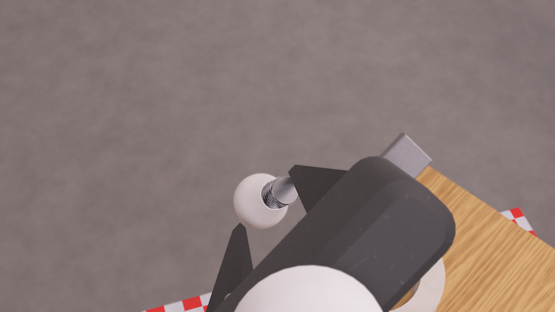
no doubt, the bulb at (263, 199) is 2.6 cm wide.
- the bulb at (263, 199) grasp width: 2.6 cm
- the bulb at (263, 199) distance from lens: 35.7 cm
